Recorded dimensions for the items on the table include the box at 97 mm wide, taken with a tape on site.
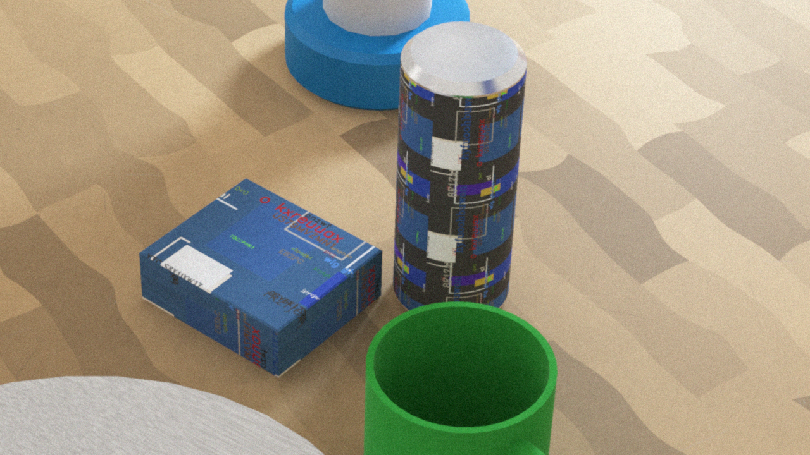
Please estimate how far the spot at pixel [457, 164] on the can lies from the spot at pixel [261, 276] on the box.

approximately 117 mm

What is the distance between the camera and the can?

approximately 934 mm

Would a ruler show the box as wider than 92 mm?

yep

